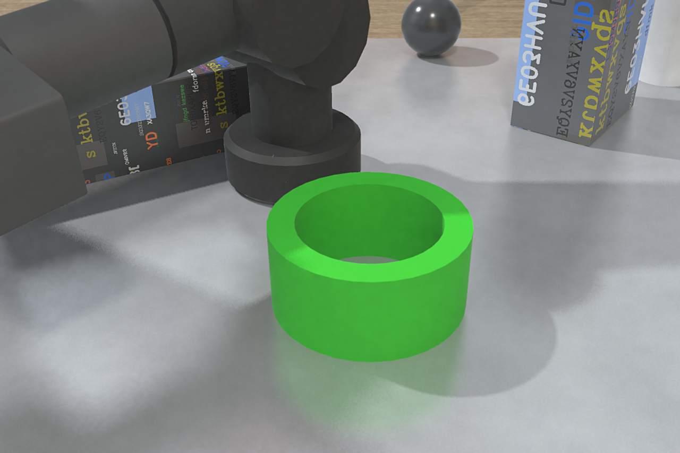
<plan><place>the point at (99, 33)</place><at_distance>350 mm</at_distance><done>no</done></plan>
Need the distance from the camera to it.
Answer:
341 mm
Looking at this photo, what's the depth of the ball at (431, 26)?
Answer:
685 mm
